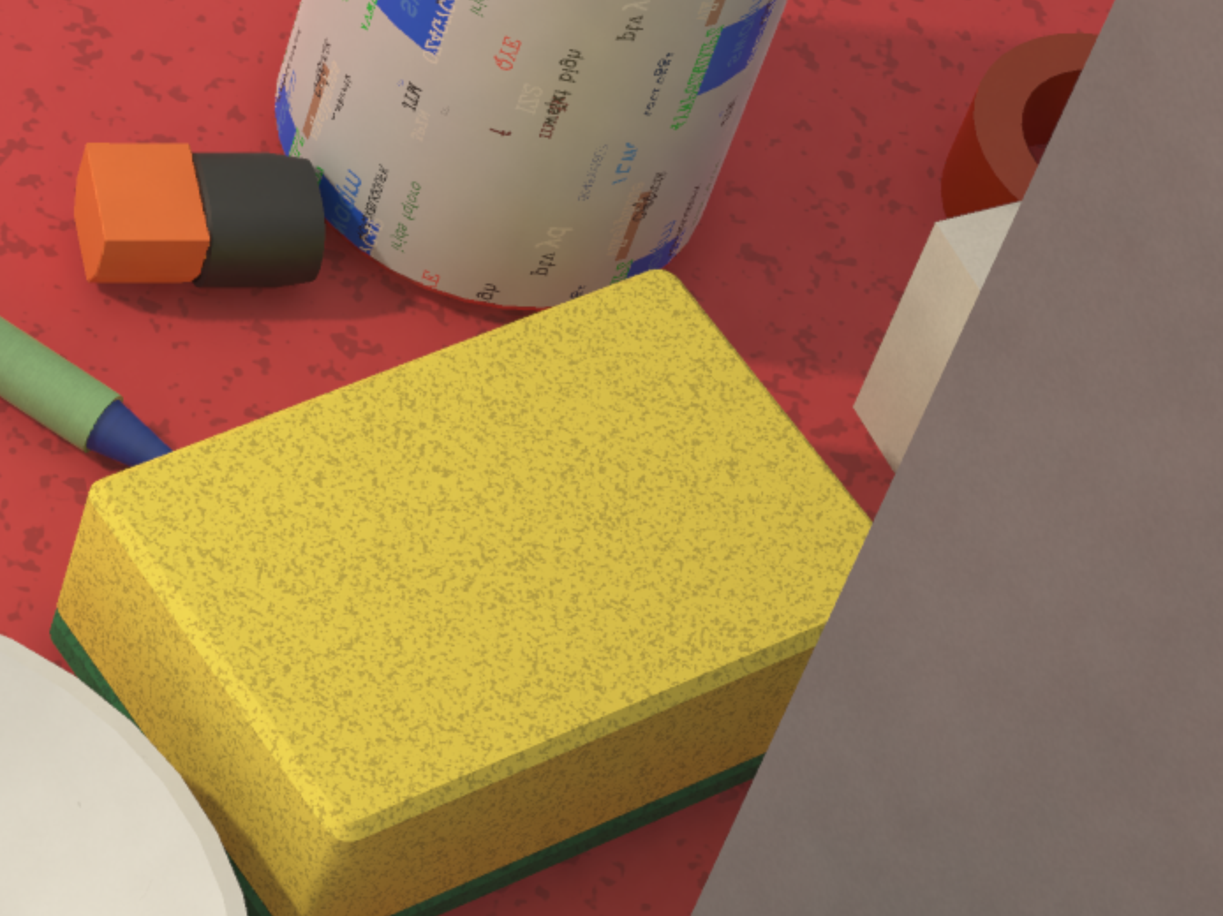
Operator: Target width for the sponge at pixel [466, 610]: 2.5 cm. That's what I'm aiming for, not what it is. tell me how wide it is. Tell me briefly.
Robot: roughly 7.9 cm
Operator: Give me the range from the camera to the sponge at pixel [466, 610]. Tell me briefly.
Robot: About 85 cm.
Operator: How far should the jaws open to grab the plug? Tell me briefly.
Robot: Looks like 2.1 cm.
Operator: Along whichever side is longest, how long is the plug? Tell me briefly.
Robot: 4 cm or so.
